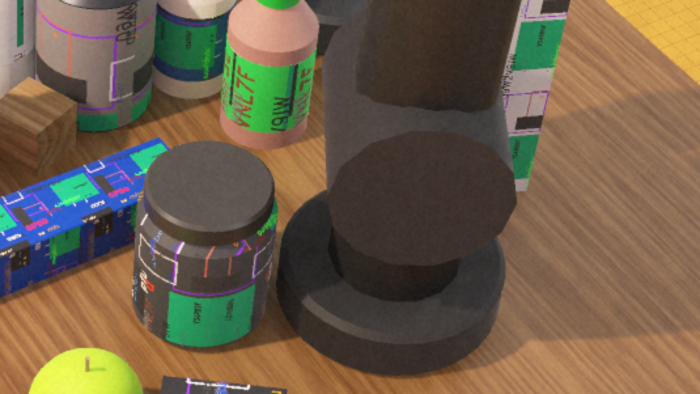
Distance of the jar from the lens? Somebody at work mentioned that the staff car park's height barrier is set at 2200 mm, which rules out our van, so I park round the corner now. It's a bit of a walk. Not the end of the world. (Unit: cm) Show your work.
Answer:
Actual span ≈ 11.7 cm
Opposite edges: (199, 346), (211, 141)
Span in pixels = sqrt((211 - 199)^2 + (346 - 141)^2) = 205 px
Focal length ≈ 1910 px
Distance = focal length * actual span / span in pixels = 1910 * 11.7 / 205 = 109.0 cm
